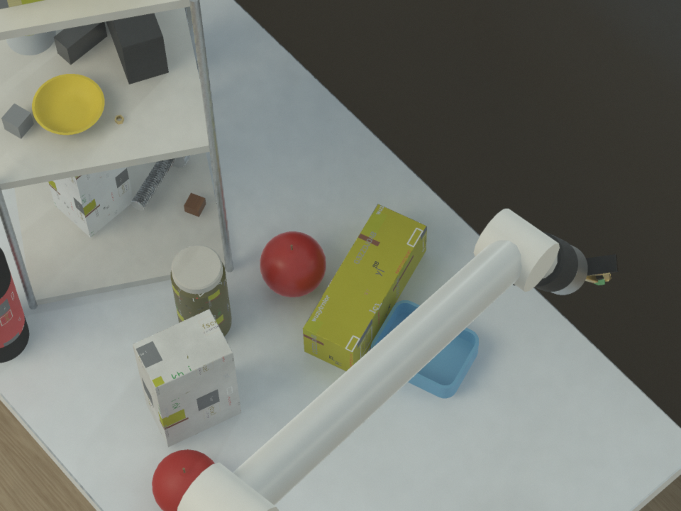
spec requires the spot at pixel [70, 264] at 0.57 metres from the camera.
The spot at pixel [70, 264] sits 2.63 metres from the camera.
